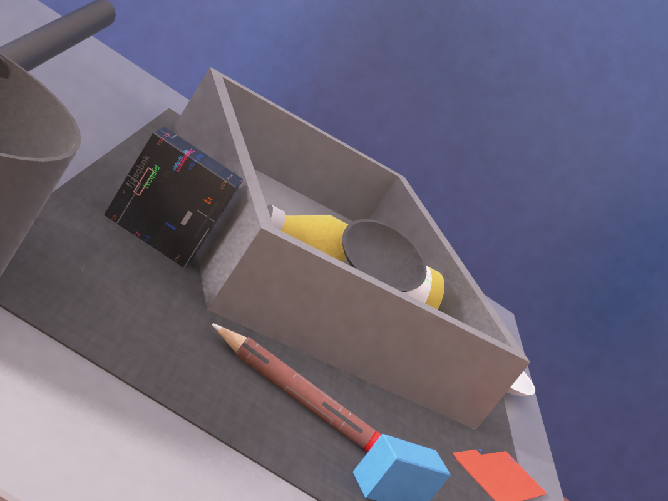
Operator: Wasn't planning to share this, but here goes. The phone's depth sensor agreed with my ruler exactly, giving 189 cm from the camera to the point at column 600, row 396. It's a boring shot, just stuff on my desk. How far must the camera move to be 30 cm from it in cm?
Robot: 159 cm
